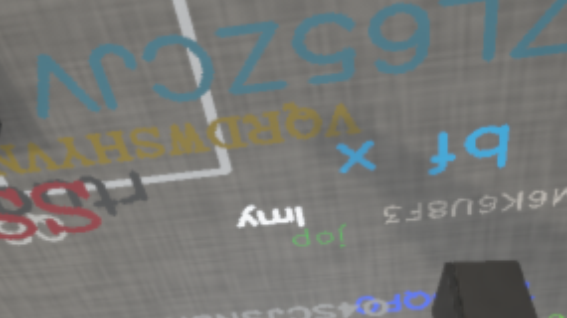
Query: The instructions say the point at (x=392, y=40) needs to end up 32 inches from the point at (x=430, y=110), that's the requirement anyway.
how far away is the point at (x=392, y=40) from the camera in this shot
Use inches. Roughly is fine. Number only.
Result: 8
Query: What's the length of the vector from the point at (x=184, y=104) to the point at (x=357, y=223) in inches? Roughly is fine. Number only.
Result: 3
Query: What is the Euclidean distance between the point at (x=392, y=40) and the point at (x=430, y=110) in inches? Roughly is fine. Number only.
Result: 1
